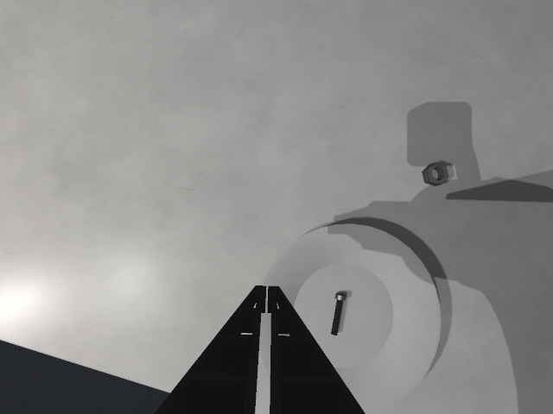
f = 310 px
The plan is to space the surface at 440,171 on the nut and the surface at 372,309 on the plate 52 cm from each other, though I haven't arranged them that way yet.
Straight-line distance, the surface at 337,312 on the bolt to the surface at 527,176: 23.7 cm.
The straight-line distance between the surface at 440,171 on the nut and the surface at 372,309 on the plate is 14.6 cm.
